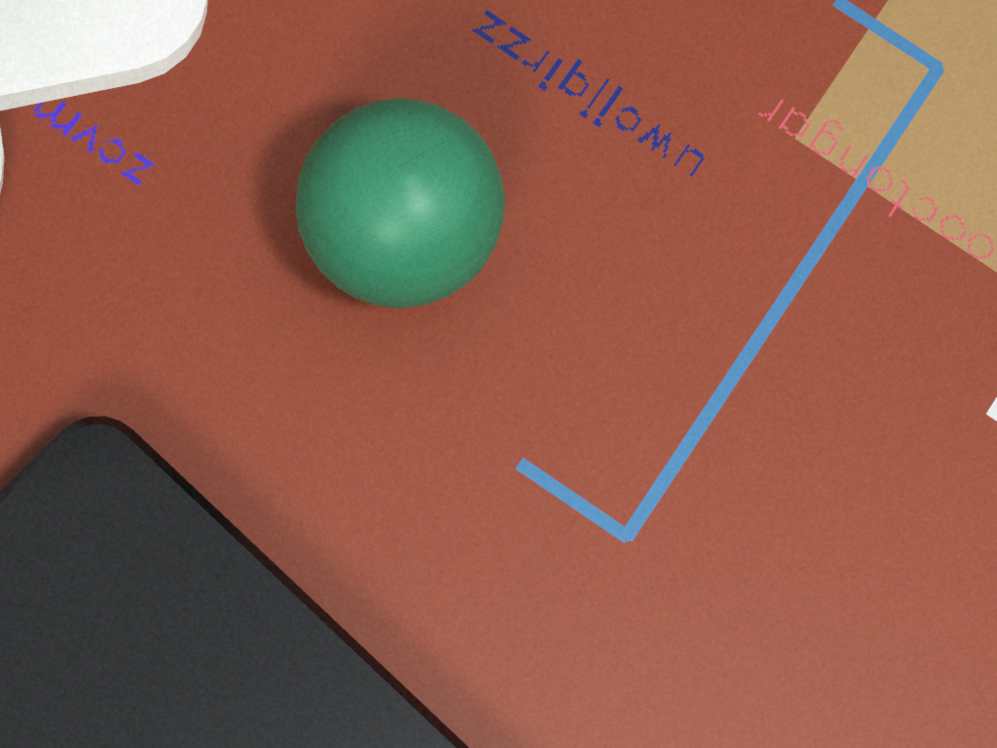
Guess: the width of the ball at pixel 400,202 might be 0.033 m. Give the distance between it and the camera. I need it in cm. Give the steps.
Actual size ≈ 3.9 cm
Edges: (326, 129), (473, 276)
Apparent size = √((473 - 326)² + (276 - 129)²) = 208 px
Focal length ≈ 2510 px
Depth = focal length · actual size / apparent size = 2510 · 3.9 / 208 = 47.1 cm
